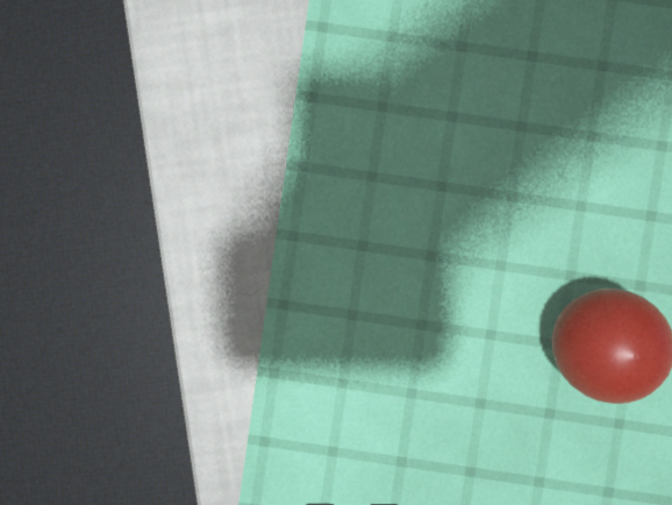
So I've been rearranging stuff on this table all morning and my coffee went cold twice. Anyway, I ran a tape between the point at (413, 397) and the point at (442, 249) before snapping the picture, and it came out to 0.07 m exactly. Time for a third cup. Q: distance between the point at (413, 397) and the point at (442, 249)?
0.07 m

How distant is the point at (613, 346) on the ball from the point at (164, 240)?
approximately 0.2 m

